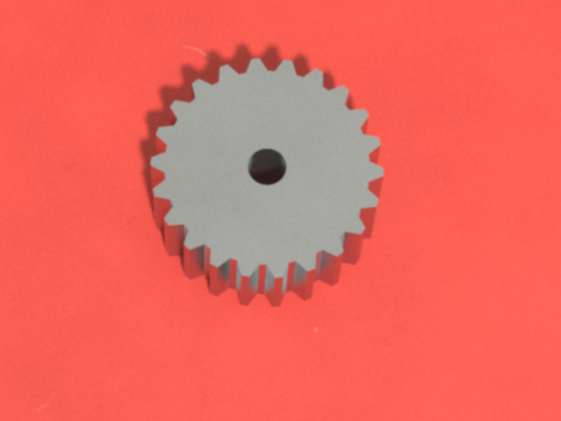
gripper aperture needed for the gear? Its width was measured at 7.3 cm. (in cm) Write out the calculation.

Real size: about 7.3 cm (given)
So the width is 7.3 cm.
